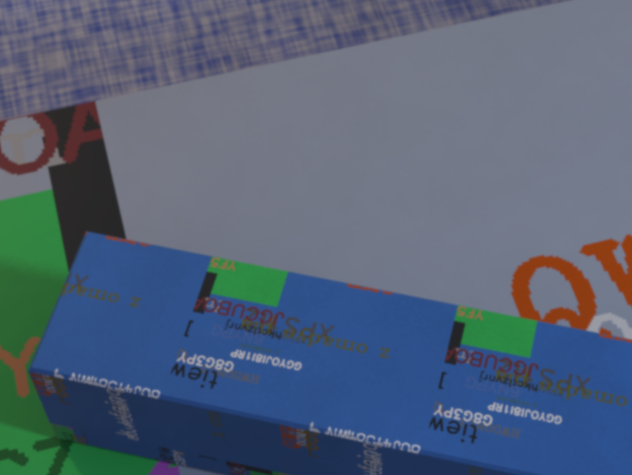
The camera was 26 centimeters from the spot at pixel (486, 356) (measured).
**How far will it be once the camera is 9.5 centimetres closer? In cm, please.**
16.5 centimetres

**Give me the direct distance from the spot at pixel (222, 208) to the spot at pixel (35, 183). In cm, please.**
about 4.3 centimetres

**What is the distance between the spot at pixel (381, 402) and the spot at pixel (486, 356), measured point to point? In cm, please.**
about 2.2 centimetres

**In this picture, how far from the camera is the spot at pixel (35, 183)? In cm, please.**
about 32.2 centimetres

